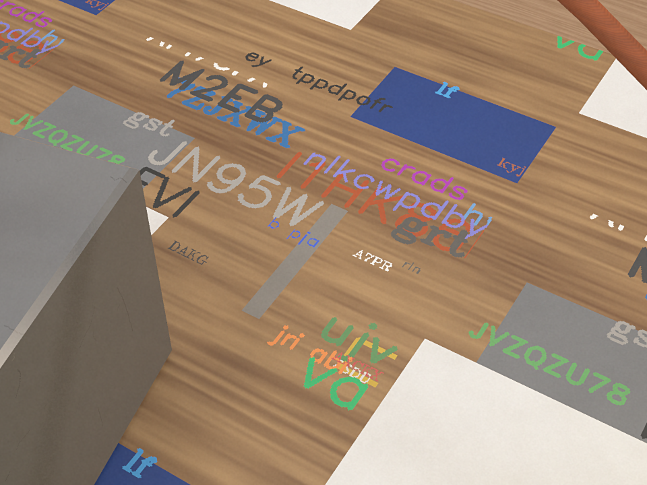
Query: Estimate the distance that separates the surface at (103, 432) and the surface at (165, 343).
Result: 4.5 cm
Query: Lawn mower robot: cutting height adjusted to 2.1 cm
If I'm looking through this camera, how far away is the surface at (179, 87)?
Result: 49.8 cm
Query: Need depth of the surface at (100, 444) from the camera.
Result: 35.3 cm
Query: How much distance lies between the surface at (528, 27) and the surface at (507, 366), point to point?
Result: 20.7 cm
